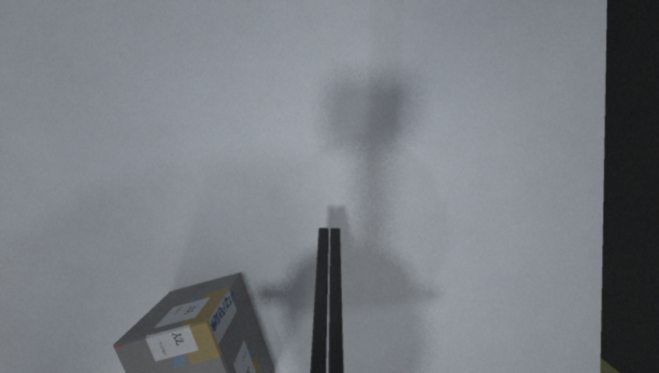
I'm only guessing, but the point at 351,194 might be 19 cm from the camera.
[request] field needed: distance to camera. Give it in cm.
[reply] Around 15.3 cm
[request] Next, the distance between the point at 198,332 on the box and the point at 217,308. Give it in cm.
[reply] Around 1.2 cm
